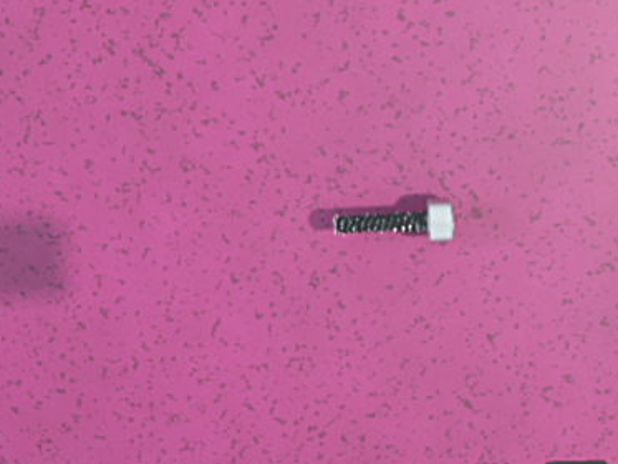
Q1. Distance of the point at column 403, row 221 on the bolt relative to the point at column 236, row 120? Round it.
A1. about 5 cm

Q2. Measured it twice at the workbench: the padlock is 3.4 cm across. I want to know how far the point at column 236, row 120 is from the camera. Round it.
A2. about 21 cm

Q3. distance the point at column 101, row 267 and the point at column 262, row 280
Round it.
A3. about 4 cm

